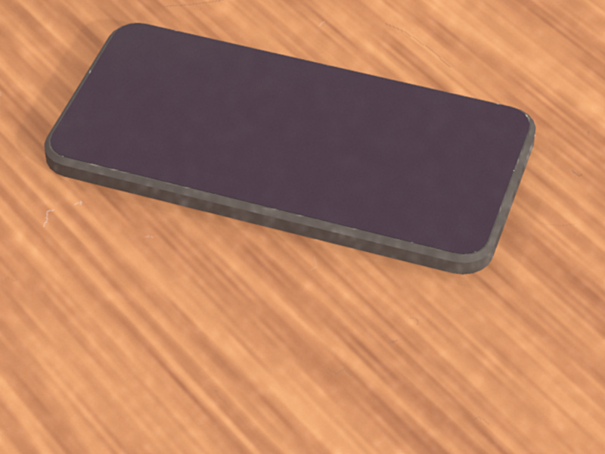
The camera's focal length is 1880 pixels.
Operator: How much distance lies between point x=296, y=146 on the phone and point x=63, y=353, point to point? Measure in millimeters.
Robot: 99 mm
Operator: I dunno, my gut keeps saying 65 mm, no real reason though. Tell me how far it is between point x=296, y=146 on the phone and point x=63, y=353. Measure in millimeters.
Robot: 99 mm
